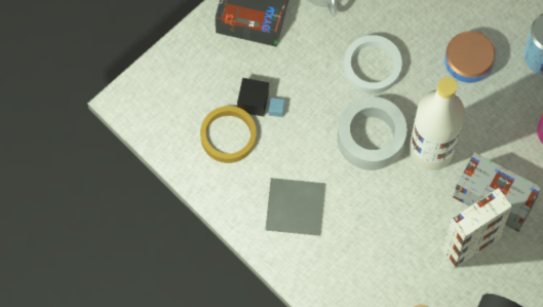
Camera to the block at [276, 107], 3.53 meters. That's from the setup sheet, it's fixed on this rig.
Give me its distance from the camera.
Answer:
3.53 meters.
